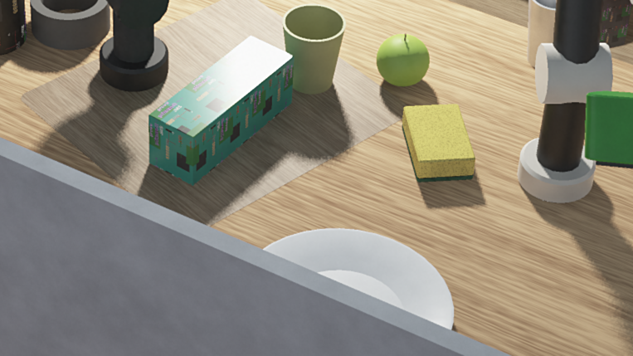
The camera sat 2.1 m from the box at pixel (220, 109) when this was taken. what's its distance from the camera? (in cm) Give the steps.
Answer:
Depth = 210.0 cm (from the question)
So the depth is 210.0 cm.
